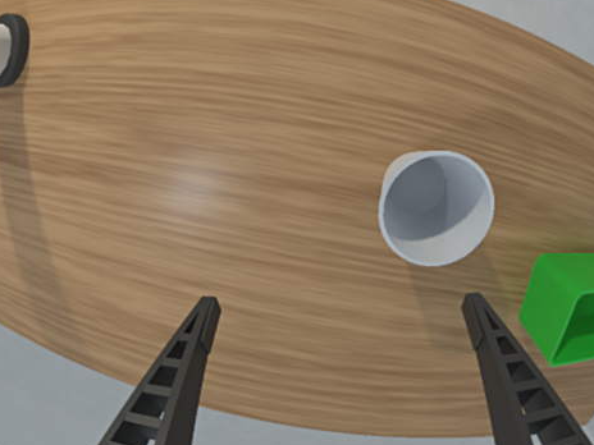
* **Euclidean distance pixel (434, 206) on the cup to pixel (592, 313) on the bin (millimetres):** 282
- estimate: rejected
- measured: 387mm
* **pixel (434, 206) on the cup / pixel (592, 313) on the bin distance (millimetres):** 387
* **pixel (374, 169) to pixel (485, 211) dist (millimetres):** 143
